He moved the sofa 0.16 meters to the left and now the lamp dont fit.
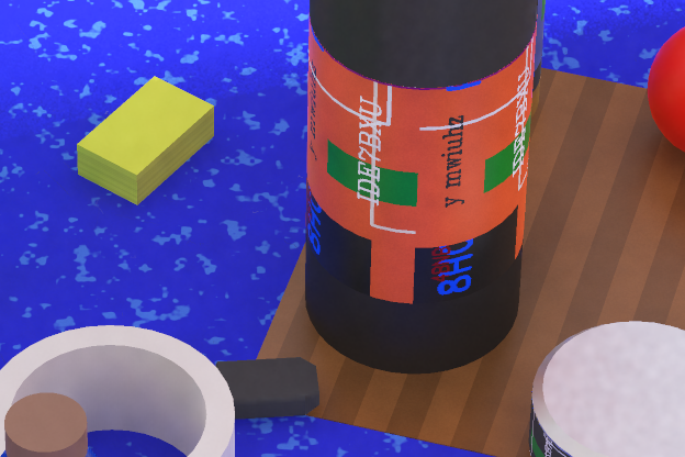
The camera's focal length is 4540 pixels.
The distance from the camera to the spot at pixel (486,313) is 1.8 meters.
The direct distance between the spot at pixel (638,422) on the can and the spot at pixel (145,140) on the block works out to 0.3 meters.
